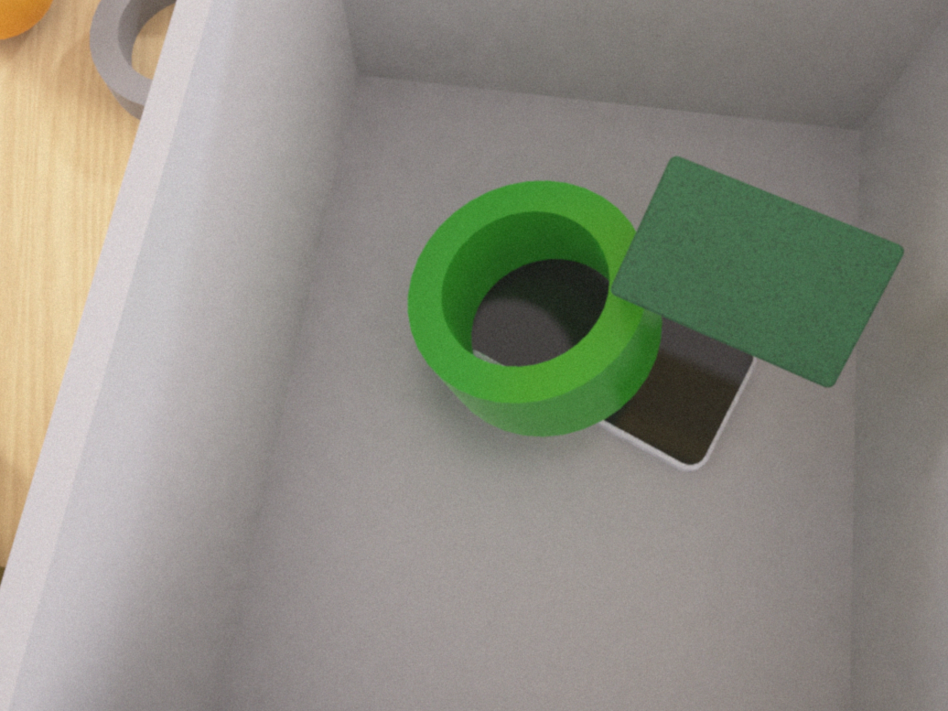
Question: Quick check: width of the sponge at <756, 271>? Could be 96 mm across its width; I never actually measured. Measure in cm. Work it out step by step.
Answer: Depth ≈ 35.5 cm
Edge pixels: (725, 343), (787, 200)
Apparent size = √((787 - 725)² + (343 - 200)²) = 156 px
Focal length ≈ 940 px
Actual size = depth · apparent size / focal length = 35.5 · 156 / 940 = 5.9 cm
